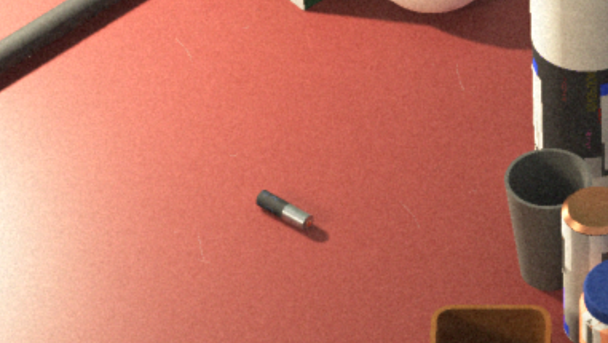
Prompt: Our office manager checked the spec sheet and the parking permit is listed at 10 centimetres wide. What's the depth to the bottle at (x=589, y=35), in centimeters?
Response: 292

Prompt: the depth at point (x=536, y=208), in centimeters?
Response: 291

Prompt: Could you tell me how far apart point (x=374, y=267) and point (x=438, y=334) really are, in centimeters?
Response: 12

